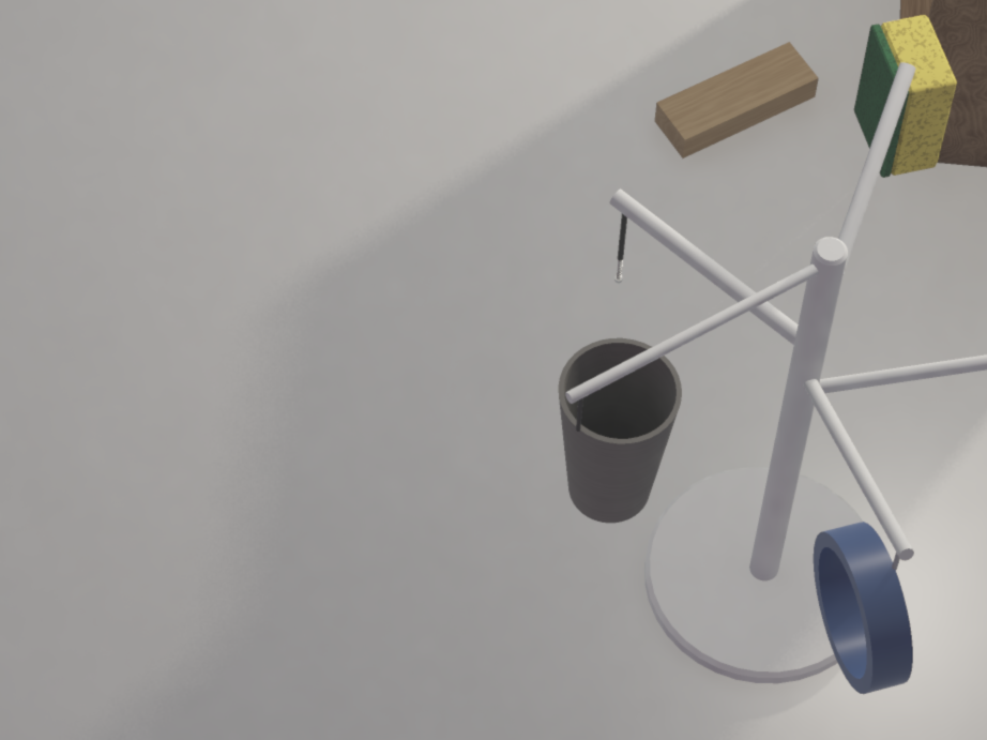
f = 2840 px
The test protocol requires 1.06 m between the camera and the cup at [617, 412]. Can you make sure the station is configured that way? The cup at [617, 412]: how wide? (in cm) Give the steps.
Distance from the camera ≈ 155.2 cm
Opposite edges: (562, 431), (670, 431)
Size in the image = 670 - 562 = 108 px
Physical size = distance from the camera · size in the image / focal length = 155.2 · 108 / 2840 = 5.9 cm
